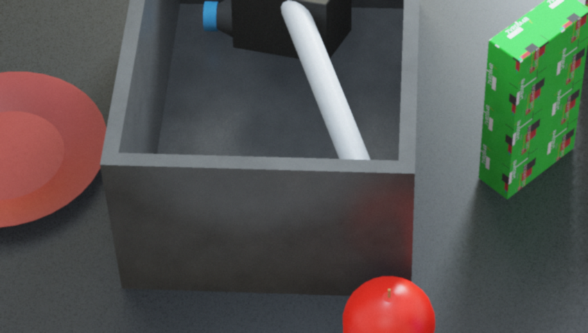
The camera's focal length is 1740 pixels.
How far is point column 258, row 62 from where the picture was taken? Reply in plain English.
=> 1.75 meters.
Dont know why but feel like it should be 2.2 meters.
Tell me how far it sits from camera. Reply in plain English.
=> Around 1.75 meters.
